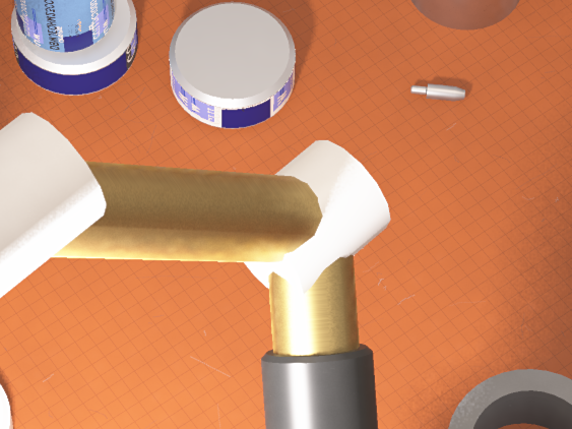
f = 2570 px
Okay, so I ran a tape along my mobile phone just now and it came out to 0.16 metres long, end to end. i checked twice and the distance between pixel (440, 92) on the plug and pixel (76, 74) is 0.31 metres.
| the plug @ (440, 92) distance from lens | 2.2 metres |
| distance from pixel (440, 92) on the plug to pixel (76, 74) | 0.31 metres |
